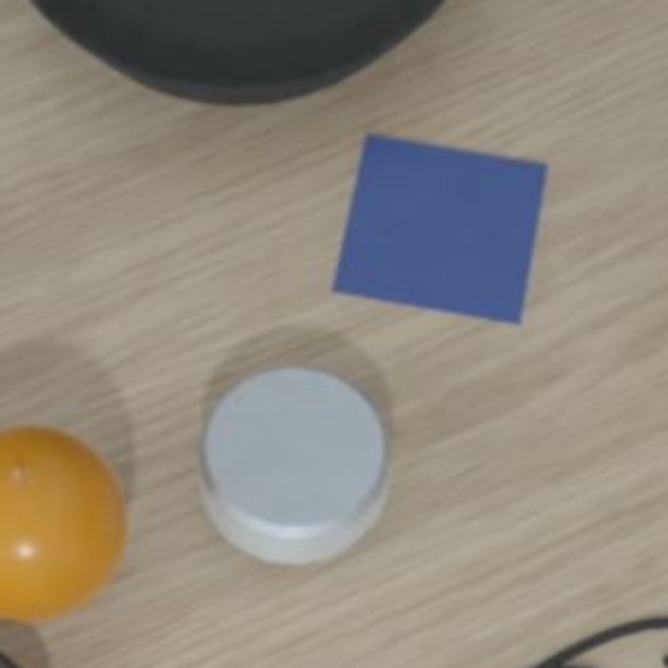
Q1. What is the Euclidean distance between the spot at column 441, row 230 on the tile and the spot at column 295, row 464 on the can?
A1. about 159 millimeters

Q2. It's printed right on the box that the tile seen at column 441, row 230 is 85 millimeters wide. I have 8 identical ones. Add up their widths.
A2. 680 millimeters

